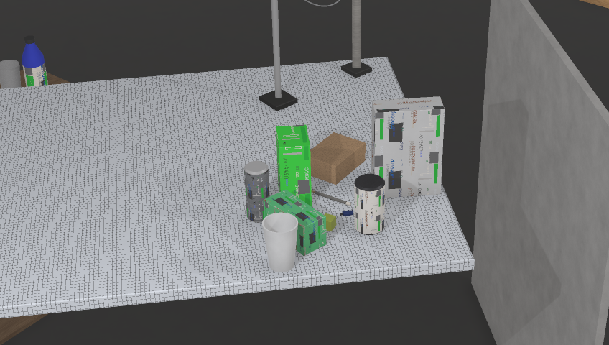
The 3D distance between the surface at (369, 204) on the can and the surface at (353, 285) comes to 4 feet.
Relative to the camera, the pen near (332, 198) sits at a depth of 9 feet.
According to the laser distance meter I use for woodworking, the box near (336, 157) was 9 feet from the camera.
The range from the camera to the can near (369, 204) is 8 feet.
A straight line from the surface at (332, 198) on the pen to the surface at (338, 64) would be 2 feet long.
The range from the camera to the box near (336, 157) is 9 feet.
